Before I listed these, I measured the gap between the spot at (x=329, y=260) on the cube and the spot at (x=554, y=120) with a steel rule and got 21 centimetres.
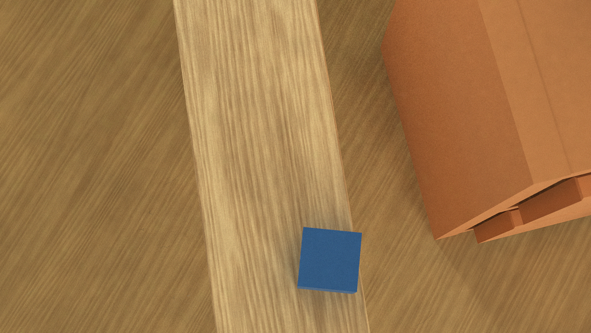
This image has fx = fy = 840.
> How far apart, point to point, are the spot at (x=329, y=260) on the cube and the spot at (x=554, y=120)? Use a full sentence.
Measured point to point, the spot at (x=329, y=260) on the cube and the spot at (x=554, y=120) are 21 centimetres apart.
